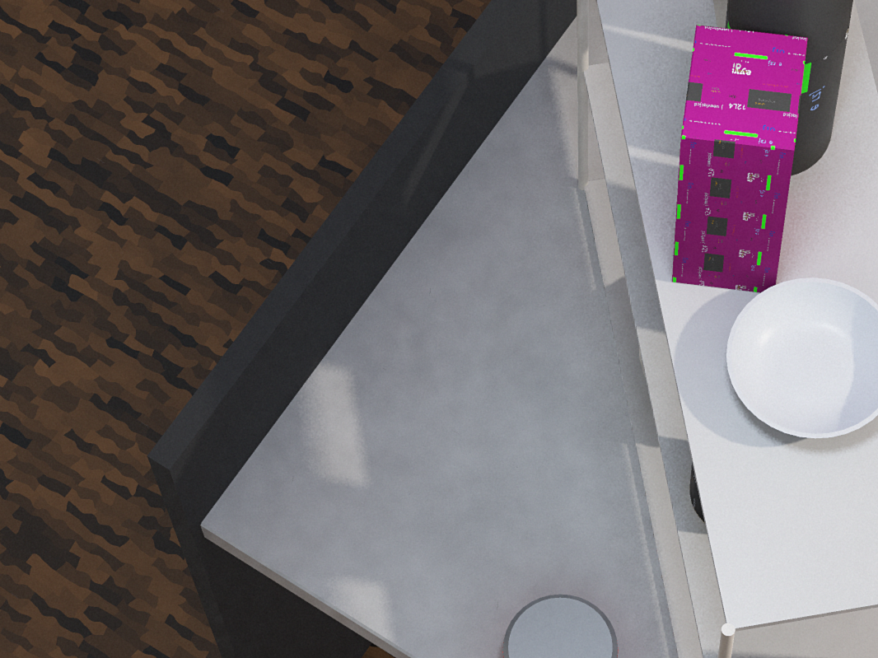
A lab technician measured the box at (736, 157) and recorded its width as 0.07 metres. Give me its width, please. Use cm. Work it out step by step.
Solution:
Actual size = 7.0 cm (given)
There's nothing to calculate: the width is 7.0 cm.
